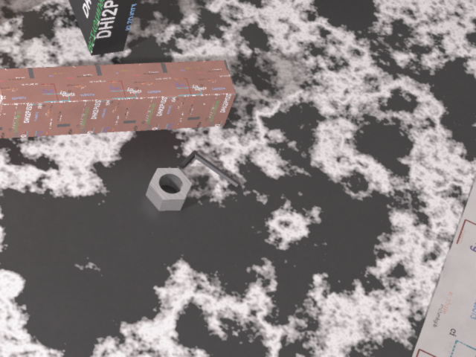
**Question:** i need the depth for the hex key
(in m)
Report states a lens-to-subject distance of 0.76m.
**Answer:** 0.76m

